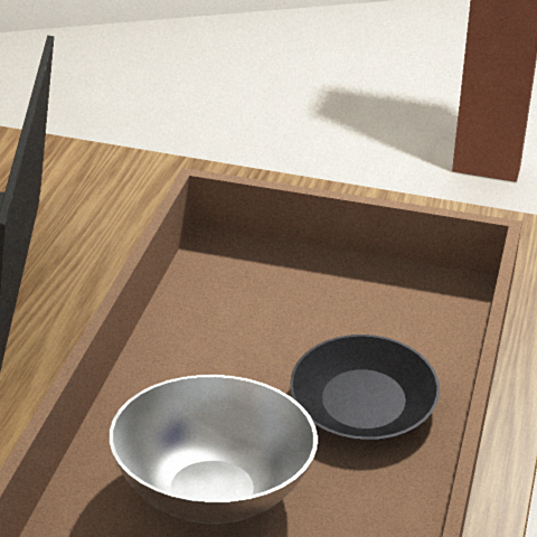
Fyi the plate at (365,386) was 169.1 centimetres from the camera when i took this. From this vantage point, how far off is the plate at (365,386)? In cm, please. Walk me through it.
Depth ≈ 169.1 cm (your figure)
There's nothing to calculate: the depth is 169.1 cm.
